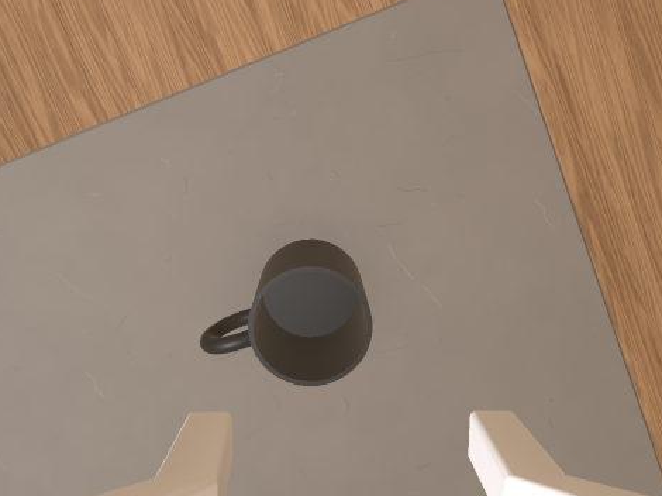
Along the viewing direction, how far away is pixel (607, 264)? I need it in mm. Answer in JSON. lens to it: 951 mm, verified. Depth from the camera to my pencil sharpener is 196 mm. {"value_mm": 951}
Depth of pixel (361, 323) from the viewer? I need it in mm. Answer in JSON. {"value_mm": 335}
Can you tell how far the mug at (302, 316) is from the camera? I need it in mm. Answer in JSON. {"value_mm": 370}
